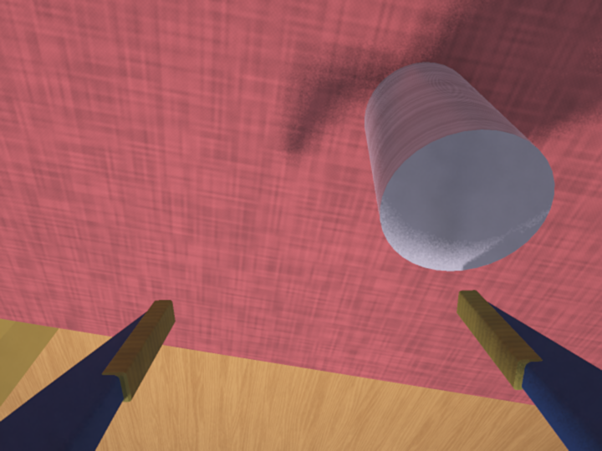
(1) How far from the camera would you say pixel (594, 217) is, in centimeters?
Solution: 19.9 centimetres
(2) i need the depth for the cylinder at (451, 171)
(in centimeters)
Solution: 10.6 centimetres
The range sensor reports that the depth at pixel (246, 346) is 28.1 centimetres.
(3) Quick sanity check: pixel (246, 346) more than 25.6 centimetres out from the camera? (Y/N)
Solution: Y
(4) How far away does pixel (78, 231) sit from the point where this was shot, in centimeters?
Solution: 23 centimetres
